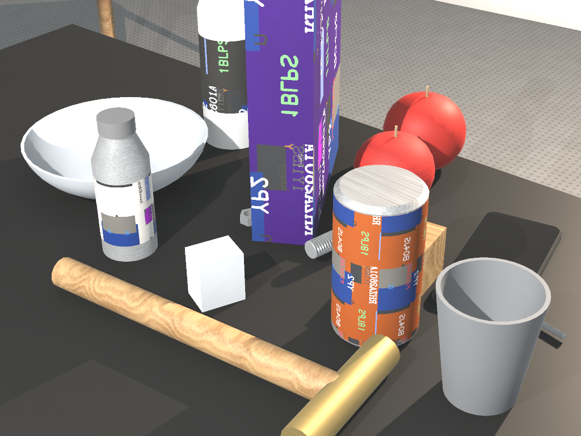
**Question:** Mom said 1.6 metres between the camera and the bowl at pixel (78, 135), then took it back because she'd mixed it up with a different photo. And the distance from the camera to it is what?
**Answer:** around 0.956 metres

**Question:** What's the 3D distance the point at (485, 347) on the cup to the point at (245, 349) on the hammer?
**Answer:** around 0.168 metres

